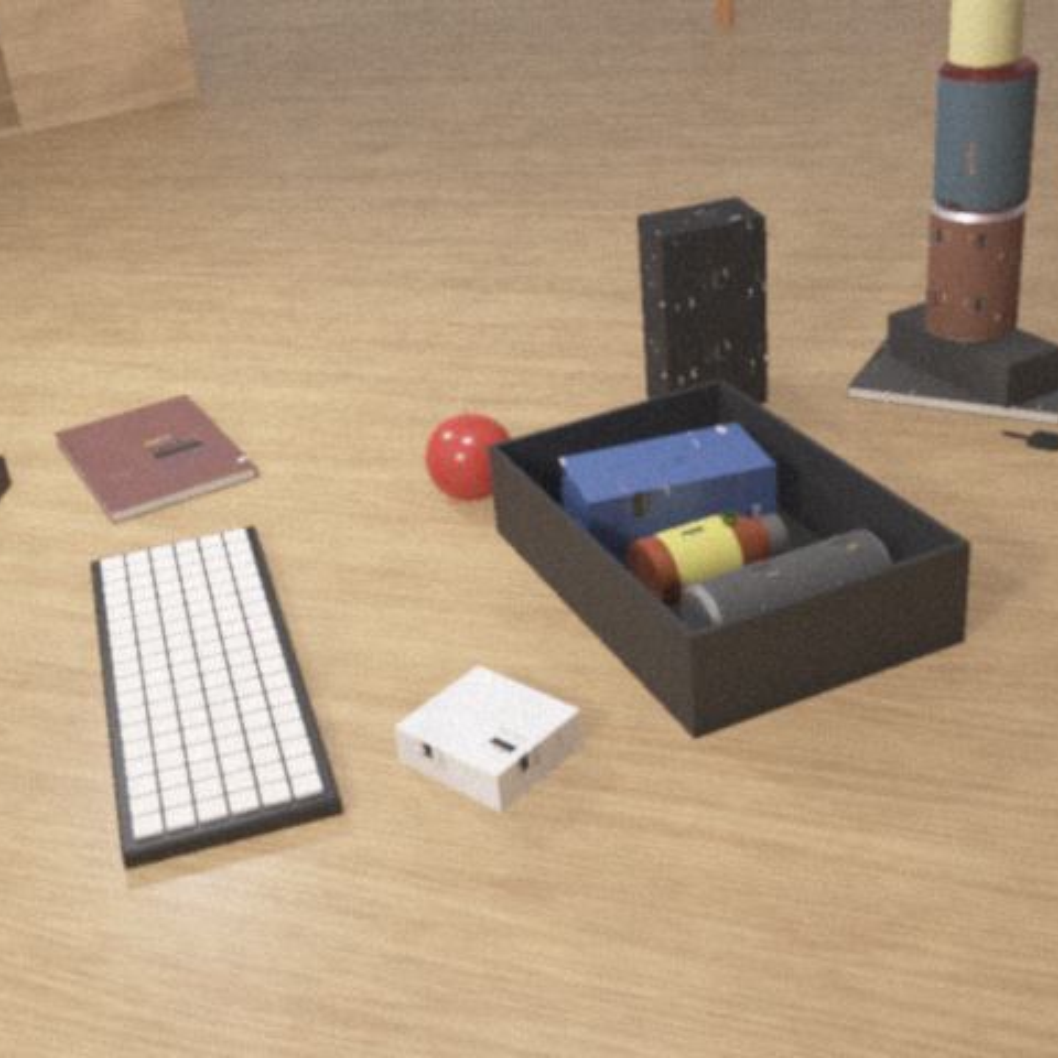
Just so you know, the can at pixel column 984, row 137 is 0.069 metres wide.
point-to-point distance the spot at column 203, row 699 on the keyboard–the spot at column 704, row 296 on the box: 0.521 metres
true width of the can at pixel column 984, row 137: 0.069 metres
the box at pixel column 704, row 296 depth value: 1.216 metres
